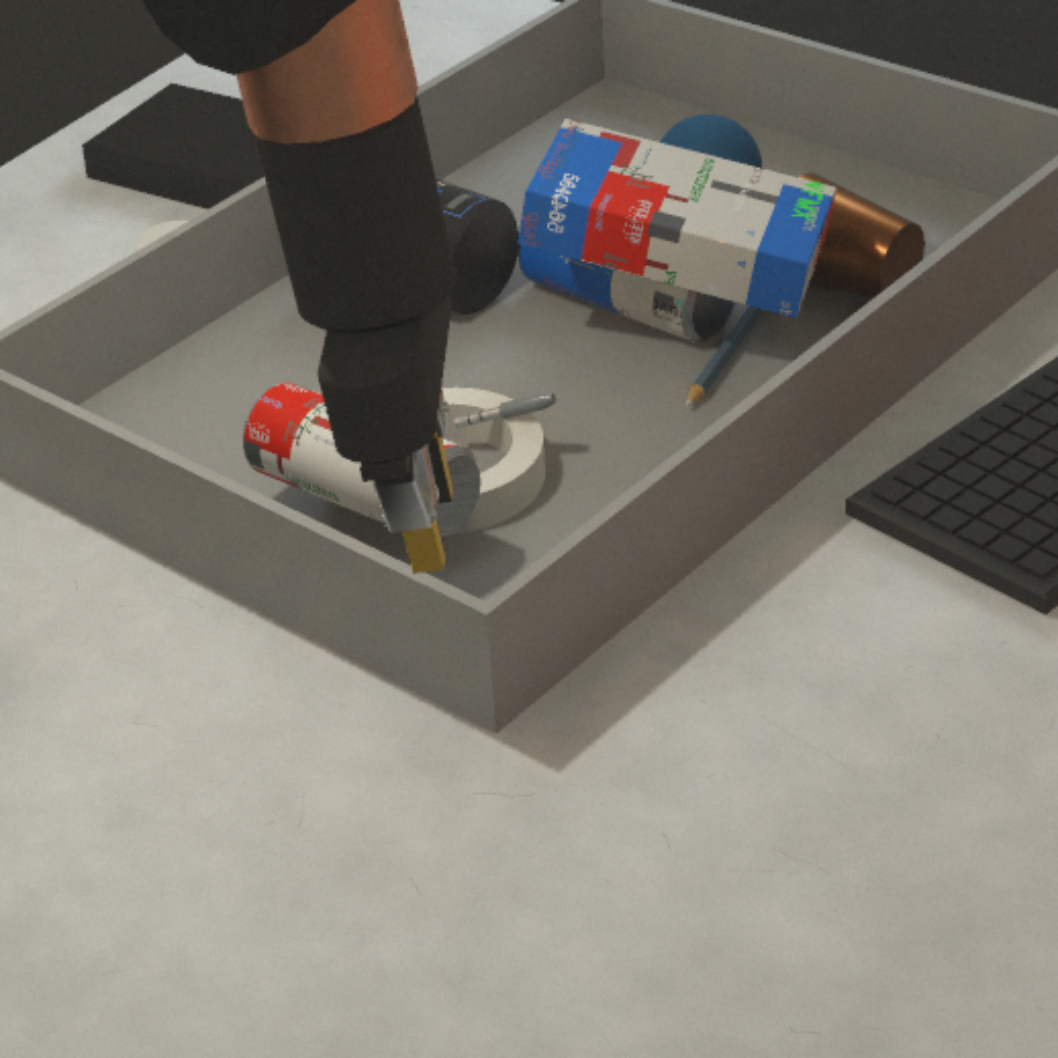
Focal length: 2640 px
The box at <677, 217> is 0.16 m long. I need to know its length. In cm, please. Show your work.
Actual size ≈ 16.0 cm (your figure)
So the length is 16.0 cm.
